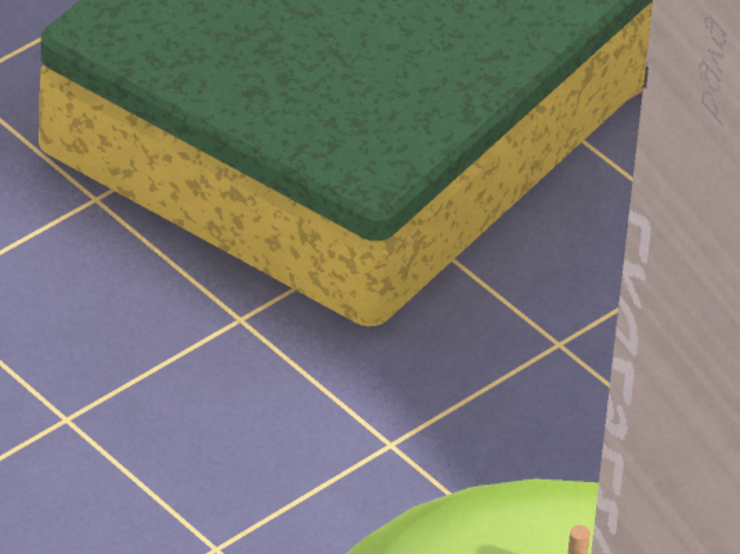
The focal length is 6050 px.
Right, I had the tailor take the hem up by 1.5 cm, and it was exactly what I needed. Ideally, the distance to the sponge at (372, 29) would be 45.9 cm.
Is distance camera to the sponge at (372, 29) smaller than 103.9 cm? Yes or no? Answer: Yes
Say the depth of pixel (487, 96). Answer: Depth: 88.5 cm.
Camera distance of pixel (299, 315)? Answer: Pixel (299, 315) sits about 88.4 cm away.
